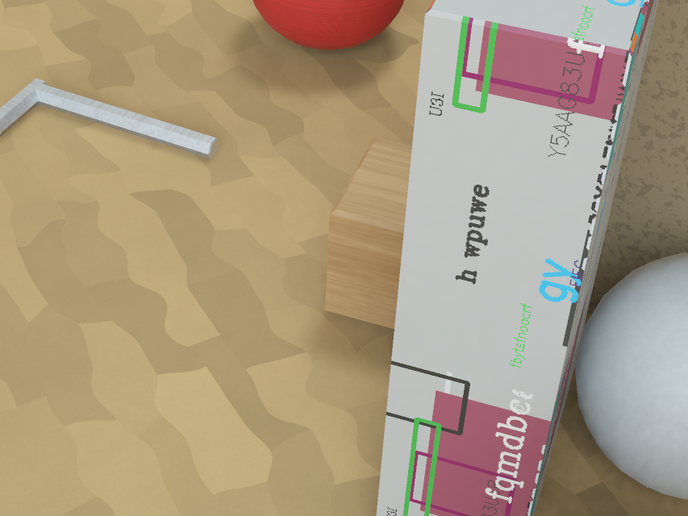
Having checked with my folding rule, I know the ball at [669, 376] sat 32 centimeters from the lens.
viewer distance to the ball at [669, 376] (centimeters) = 32
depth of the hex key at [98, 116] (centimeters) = 48
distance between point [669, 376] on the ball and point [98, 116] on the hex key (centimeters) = 25
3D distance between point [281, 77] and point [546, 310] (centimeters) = 26
